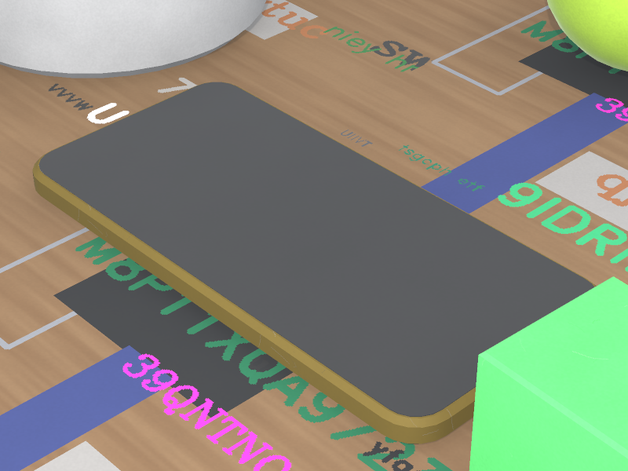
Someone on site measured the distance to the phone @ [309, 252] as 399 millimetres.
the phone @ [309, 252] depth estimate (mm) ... 399
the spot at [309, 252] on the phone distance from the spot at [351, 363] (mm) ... 46
